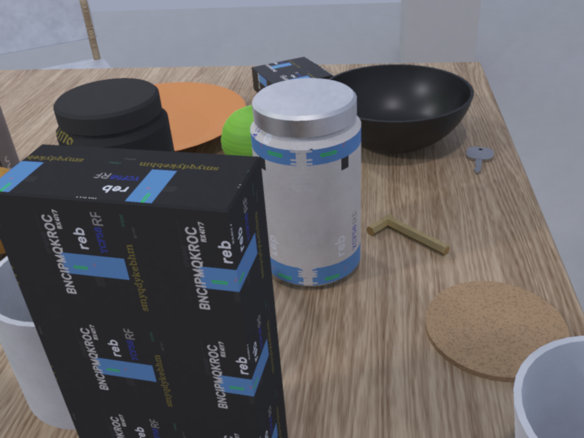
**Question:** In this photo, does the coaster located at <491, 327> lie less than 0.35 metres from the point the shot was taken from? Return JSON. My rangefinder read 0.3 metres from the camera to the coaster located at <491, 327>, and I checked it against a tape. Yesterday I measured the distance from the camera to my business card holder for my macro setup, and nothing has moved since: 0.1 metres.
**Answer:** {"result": true}

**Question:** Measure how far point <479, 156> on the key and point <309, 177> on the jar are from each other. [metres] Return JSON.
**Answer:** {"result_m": 0.2}

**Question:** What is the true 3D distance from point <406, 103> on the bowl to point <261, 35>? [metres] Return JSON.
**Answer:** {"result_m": 2.92}

